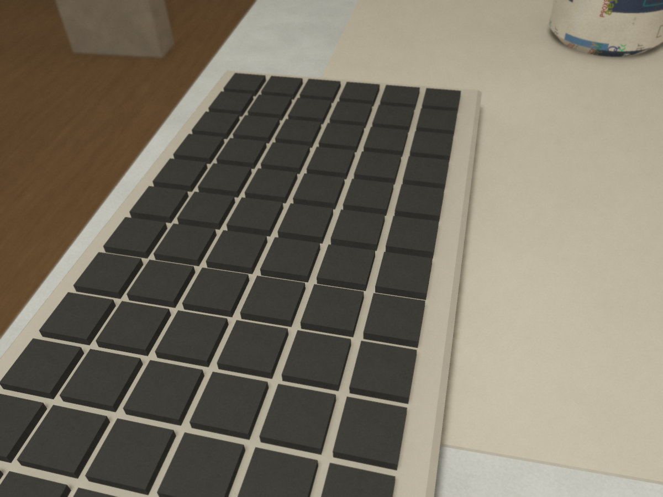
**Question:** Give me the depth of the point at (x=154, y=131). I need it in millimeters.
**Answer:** 1683 mm.

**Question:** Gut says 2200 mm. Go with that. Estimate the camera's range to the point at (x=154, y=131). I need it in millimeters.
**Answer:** 1683 mm.

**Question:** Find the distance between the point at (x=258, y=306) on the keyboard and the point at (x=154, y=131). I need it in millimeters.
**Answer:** 1612 mm.

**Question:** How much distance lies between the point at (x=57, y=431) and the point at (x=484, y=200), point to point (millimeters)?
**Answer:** 173 mm.

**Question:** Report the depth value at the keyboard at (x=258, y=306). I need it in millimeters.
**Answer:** 183 mm.

